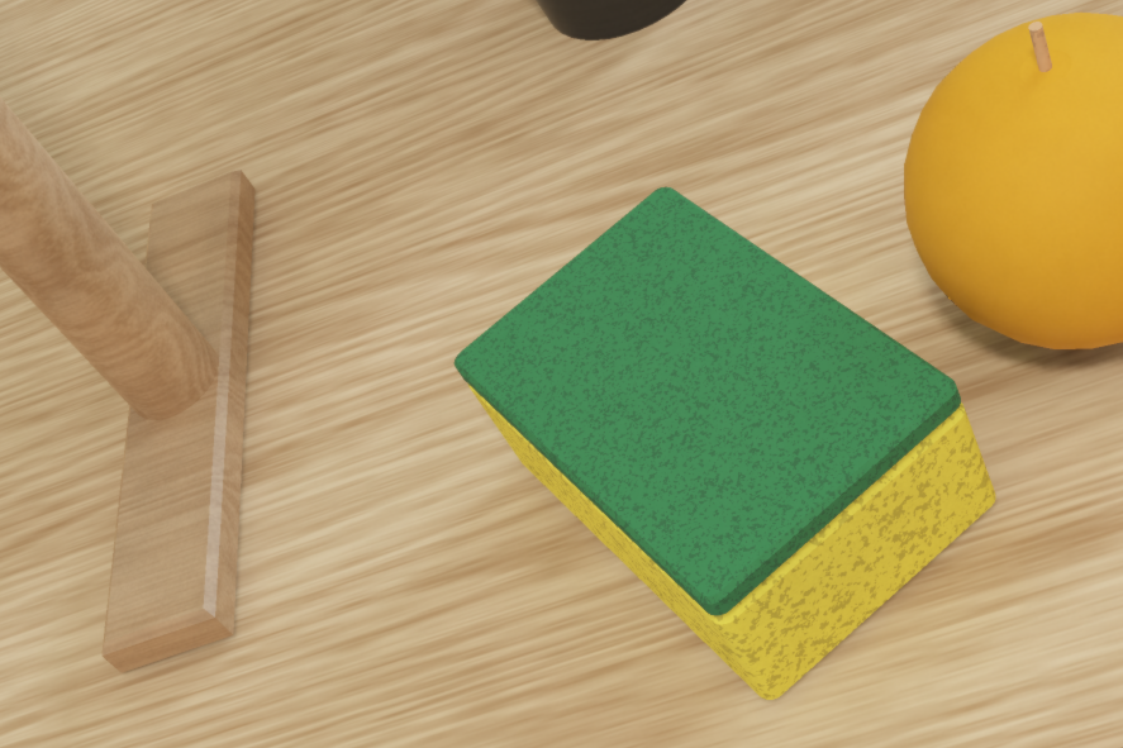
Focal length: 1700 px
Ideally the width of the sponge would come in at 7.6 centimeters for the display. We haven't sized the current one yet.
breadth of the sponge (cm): 6.9
